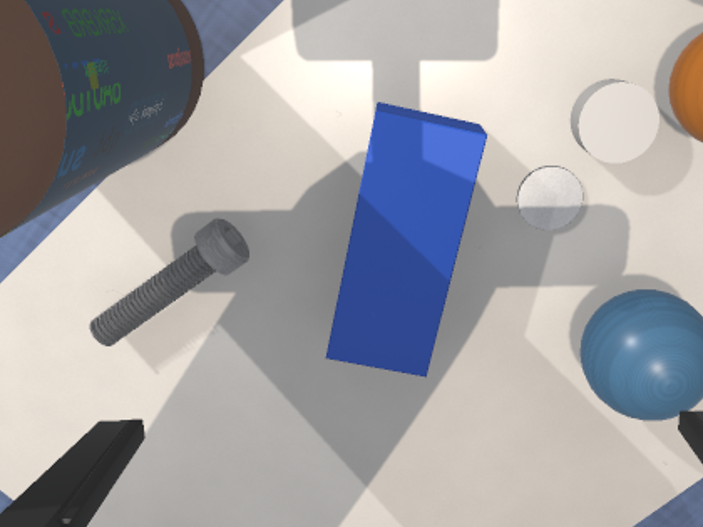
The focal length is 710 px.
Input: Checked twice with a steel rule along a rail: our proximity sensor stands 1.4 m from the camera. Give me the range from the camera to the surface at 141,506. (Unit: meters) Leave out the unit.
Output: 0.303
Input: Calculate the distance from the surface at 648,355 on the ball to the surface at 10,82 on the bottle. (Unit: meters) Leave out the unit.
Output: 0.19
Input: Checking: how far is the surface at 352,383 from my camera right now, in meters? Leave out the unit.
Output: 0.278
